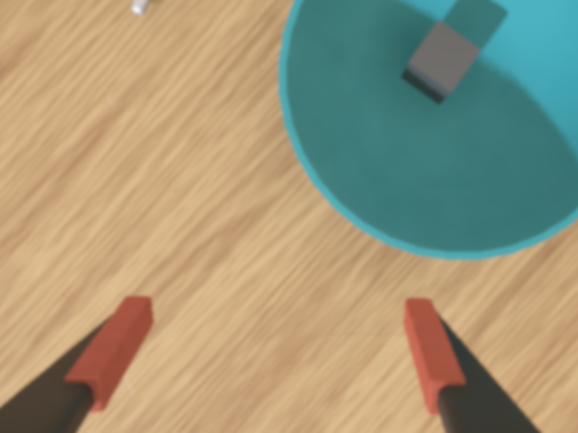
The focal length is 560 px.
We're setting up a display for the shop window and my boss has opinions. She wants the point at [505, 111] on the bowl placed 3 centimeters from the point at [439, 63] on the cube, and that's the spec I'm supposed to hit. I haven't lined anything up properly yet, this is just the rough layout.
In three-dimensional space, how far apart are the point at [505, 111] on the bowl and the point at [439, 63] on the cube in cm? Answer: 4
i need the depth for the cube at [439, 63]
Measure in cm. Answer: 23
